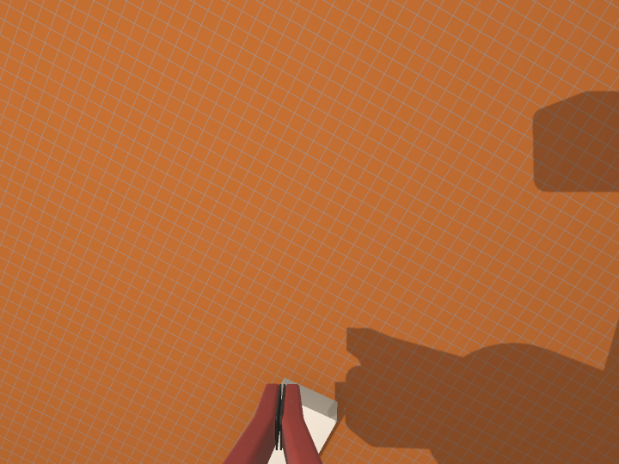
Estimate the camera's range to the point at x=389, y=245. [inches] approximately 10.3 inches
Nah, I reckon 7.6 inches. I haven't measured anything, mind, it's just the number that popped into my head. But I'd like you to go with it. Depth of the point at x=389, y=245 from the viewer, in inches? approximately 10.3 inches
